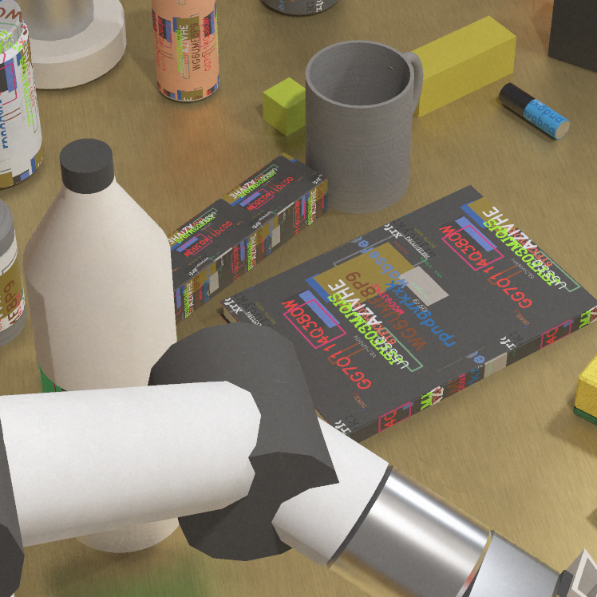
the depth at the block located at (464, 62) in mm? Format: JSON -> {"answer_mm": 1566}
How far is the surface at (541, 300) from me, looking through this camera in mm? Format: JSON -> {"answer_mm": 1400}
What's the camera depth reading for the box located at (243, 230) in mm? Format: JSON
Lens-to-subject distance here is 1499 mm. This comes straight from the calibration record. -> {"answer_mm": 1499}
